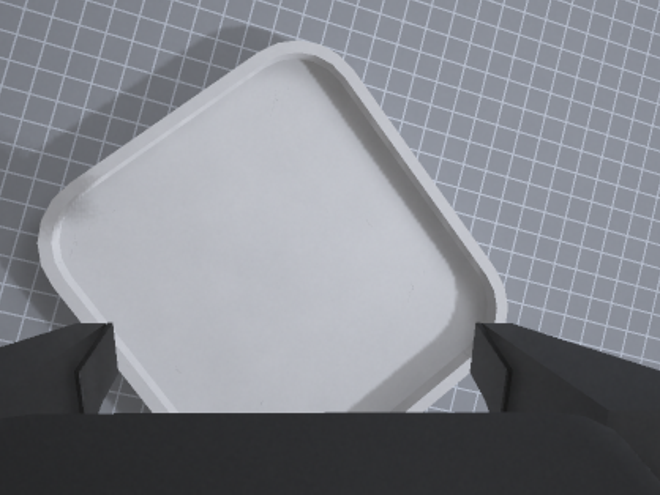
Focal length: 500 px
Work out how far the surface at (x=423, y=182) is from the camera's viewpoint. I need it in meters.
0.177 meters

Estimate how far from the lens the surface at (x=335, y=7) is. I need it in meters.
0.176 meters

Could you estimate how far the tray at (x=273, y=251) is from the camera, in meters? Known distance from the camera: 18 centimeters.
0.18 meters

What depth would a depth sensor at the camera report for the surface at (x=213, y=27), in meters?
0.173 meters

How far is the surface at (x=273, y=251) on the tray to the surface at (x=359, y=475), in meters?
0.127 meters

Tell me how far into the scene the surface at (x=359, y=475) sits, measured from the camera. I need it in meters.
0.058 meters

